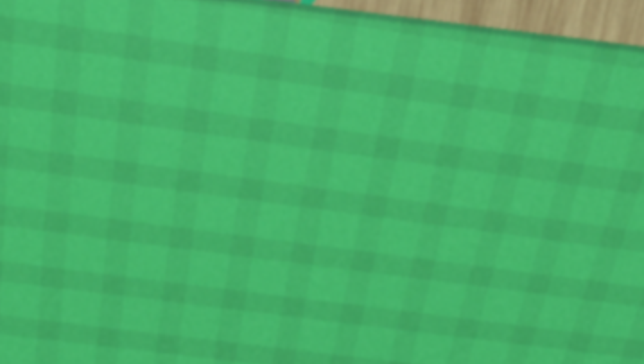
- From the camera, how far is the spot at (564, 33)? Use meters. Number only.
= 0.16
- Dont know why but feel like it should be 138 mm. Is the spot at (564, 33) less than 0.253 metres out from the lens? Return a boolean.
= true
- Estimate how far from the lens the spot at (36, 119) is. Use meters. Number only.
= 0.159
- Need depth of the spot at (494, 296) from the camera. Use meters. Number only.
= 0.18
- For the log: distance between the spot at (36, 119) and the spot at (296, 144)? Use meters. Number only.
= 0.049
